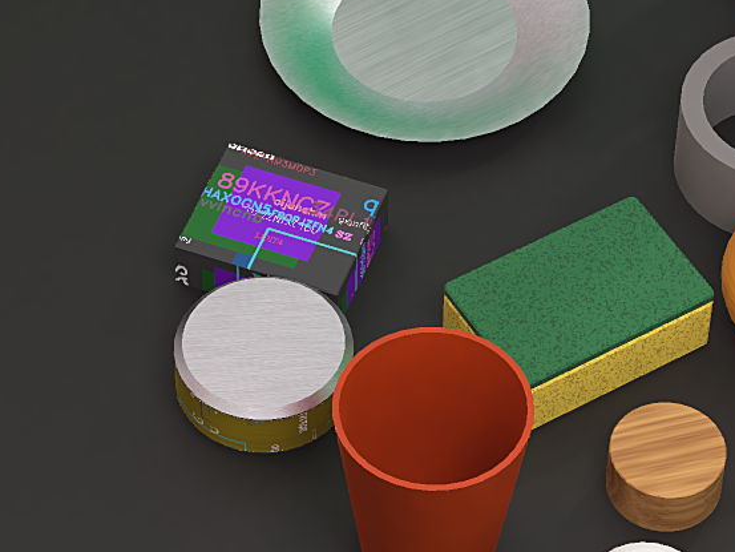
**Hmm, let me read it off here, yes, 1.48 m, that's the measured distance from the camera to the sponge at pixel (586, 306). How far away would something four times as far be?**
5.92 m.

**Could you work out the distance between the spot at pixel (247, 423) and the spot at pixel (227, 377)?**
0.02 m.

